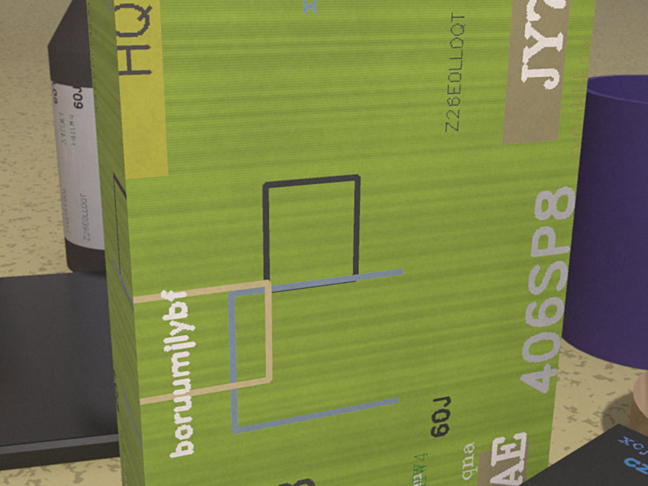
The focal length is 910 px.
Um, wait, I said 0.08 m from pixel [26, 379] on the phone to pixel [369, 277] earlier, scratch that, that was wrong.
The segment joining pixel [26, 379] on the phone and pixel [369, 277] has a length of 0.17 m.
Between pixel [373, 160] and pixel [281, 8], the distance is 0.03 m.
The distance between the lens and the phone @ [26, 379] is 0.31 m.
